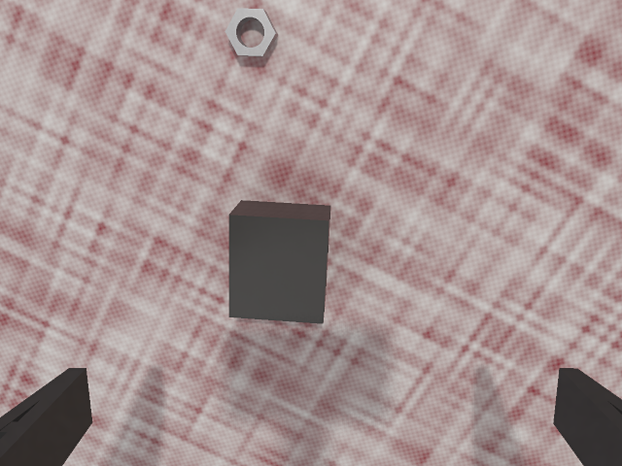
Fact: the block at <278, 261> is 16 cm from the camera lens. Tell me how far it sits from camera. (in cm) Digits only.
16
